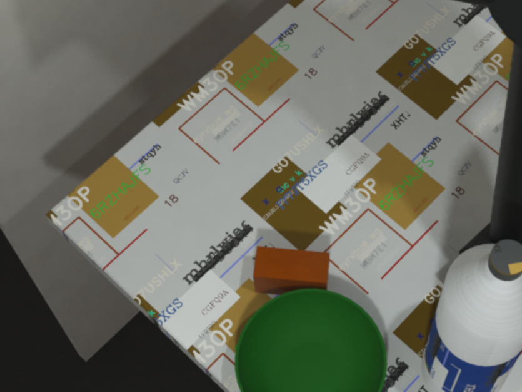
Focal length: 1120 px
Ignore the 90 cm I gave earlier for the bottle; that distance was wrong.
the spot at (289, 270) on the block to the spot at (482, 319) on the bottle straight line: 28.8 cm.
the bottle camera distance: 94.5 cm.
